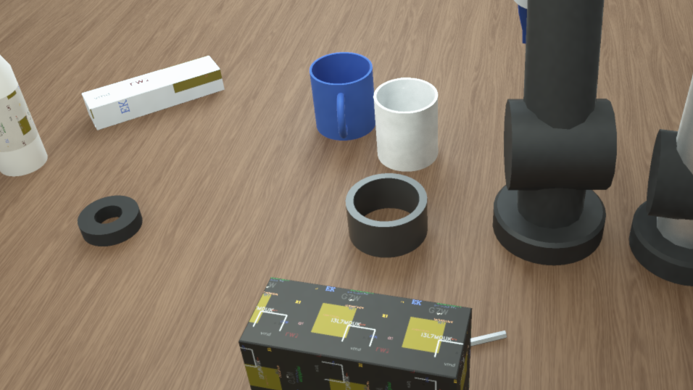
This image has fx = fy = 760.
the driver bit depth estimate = 0.764 metres
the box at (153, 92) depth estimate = 1.082 metres
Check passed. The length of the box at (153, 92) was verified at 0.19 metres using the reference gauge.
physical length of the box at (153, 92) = 0.19 metres
